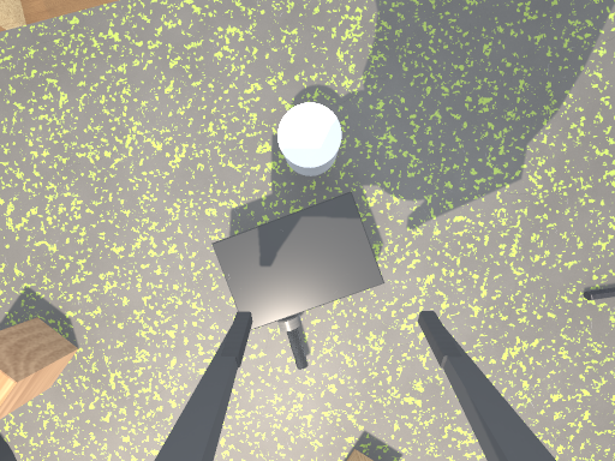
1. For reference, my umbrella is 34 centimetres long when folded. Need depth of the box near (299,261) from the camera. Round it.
14 centimetres.
